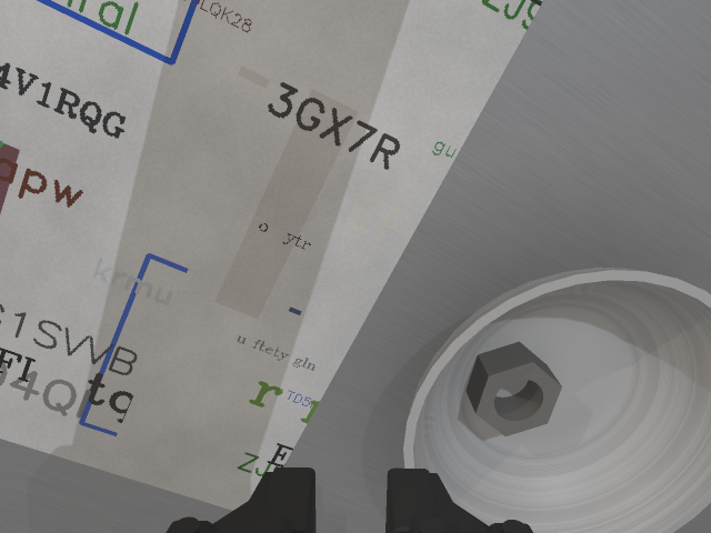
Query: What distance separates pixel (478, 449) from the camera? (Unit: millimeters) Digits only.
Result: 217
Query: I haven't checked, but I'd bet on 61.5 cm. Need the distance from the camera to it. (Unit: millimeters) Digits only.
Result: 217
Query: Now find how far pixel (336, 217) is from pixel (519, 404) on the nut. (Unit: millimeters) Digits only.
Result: 91
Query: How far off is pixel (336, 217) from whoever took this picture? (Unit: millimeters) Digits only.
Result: 187
